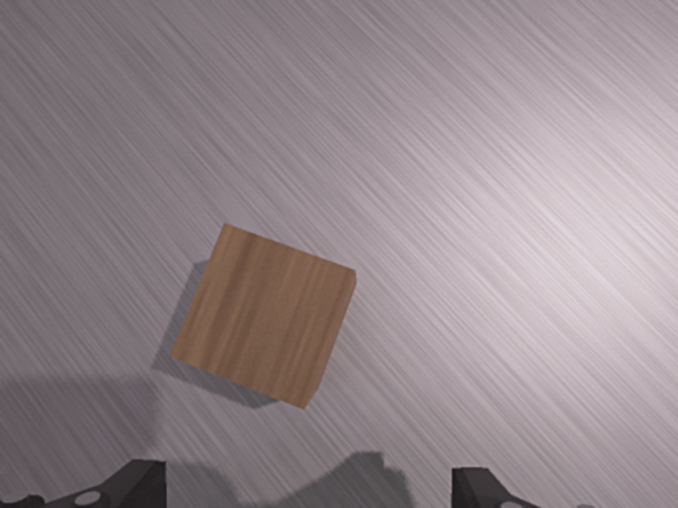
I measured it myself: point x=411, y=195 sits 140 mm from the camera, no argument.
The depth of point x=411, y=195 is 140 mm.
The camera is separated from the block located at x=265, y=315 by 103 mm.
